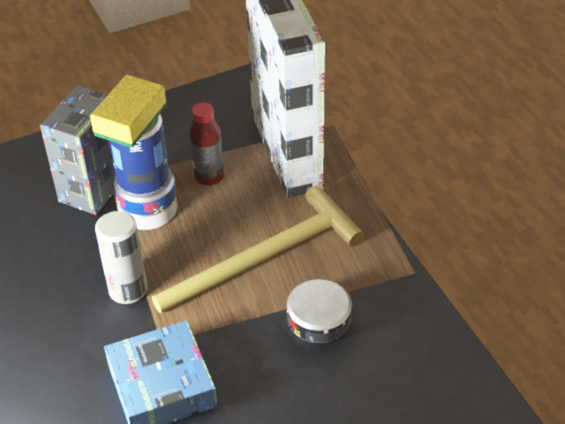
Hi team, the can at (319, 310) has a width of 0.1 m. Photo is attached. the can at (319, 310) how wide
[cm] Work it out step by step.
Real size: about 10.0 cm (your figure)
So the width is 10.0 cm.
